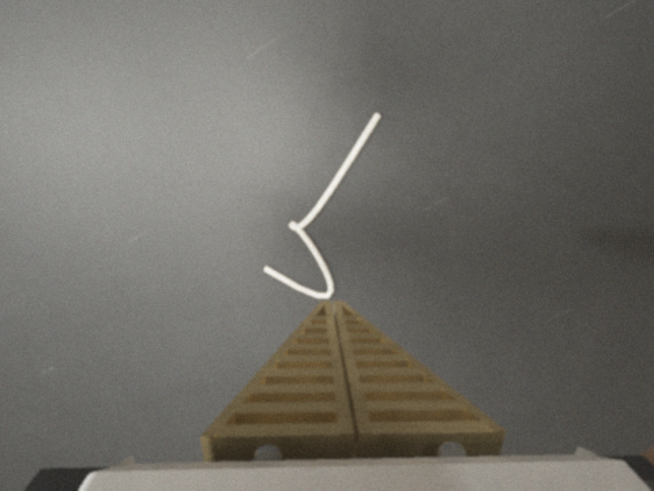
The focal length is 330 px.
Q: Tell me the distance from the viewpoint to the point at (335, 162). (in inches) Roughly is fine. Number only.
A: 11
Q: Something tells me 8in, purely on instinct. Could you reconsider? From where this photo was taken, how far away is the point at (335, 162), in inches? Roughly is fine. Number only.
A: 11
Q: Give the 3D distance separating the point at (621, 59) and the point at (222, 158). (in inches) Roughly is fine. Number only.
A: 13
